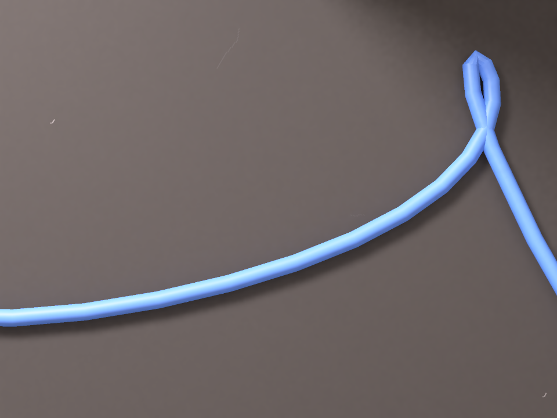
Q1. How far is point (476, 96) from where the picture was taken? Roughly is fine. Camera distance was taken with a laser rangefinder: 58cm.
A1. 58cm

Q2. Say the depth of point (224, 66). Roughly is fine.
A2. 58cm

